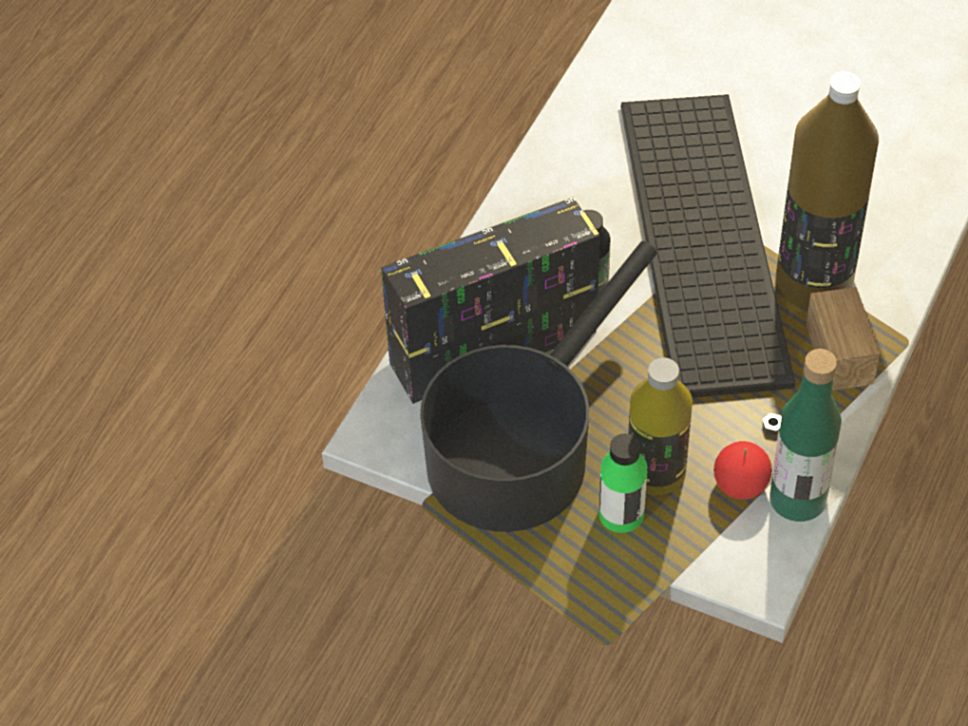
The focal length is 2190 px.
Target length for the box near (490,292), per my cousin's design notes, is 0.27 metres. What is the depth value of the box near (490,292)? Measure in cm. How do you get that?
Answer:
Actual size ≈ 23.4 cm
Edge pixels: (387, 338), (598, 261)
Size in the image = √((598 − 387)² + (338 − 261)²) = 225 px
Distance = focal length × actual size / size in the image = 2190 × 23.4 / 225 = 227.8 cm
